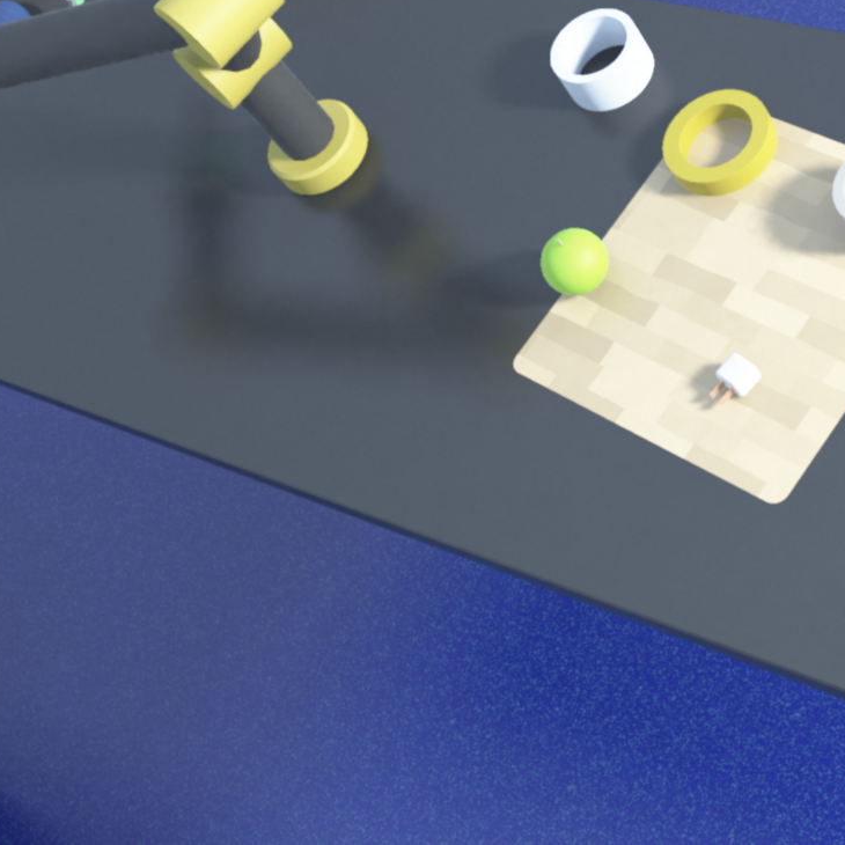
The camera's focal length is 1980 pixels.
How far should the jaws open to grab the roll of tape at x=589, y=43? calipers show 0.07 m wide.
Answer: 0.07 m.
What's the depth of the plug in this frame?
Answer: 1.35 m.
